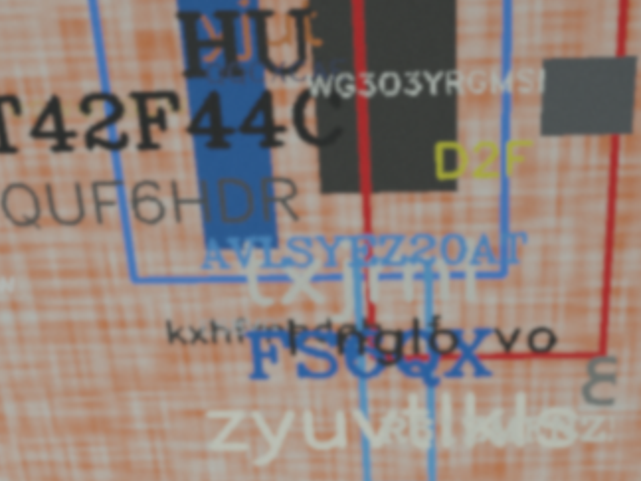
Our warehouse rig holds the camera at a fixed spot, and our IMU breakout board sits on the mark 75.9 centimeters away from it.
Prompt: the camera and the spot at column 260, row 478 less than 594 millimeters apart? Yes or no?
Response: yes

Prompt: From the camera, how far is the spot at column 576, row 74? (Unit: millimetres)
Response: 334

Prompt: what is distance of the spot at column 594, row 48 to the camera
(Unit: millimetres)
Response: 330

